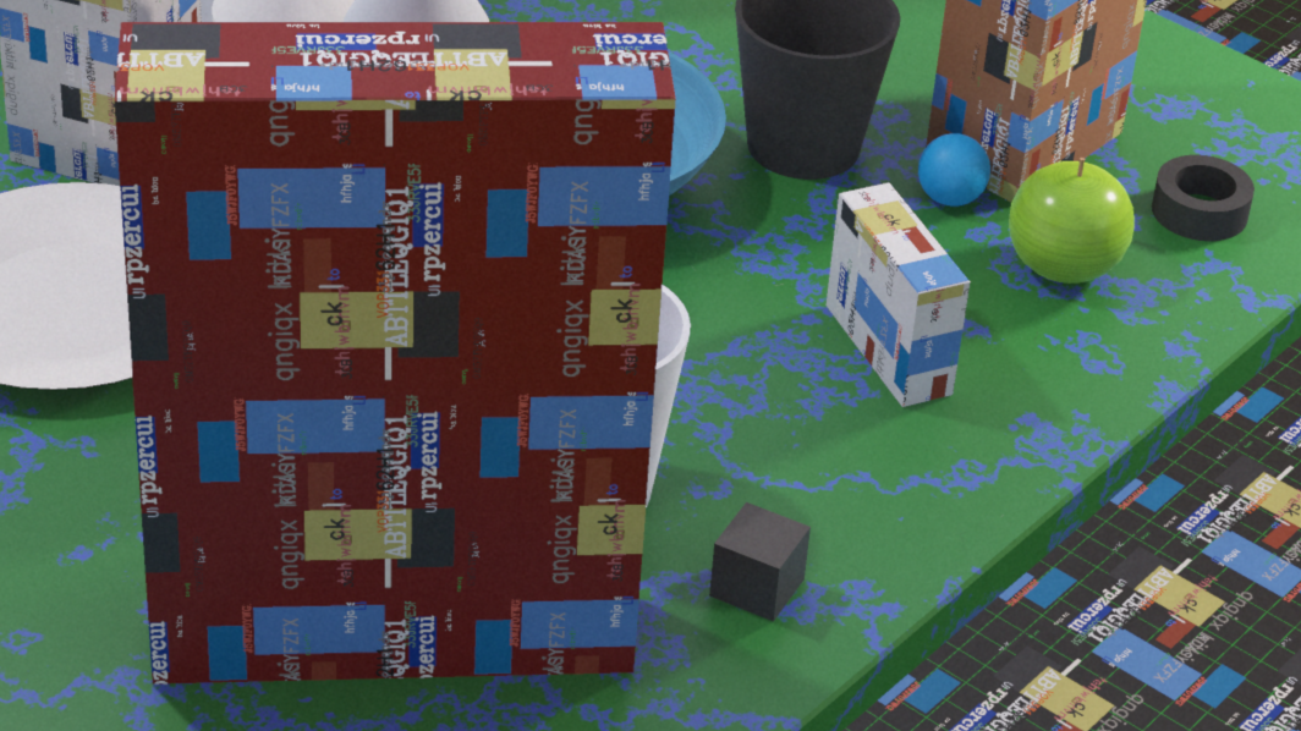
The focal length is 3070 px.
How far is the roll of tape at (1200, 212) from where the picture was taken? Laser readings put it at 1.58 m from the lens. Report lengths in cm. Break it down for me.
Depth = 158.0 cm (from the question)
There's nothing to calculate: the depth is 158.0 cm.
